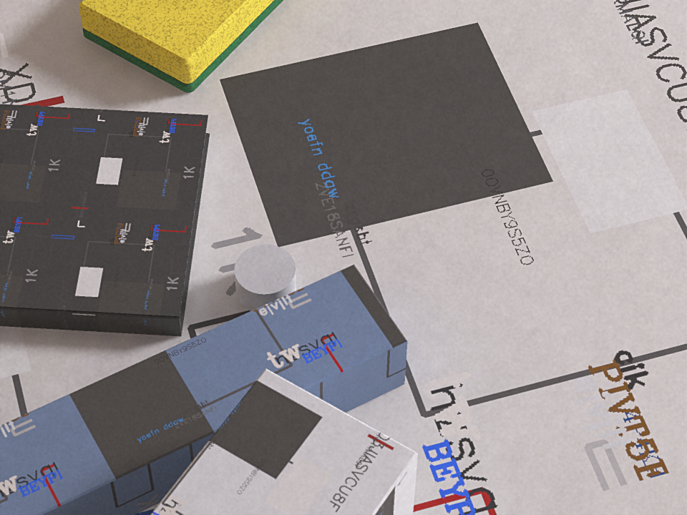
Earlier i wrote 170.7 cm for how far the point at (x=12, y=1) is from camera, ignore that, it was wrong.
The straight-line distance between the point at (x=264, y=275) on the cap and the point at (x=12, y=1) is 23.5 cm.
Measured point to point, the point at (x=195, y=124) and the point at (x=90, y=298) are 11.2 cm apart.
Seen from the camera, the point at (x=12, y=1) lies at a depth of 92.2 cm.
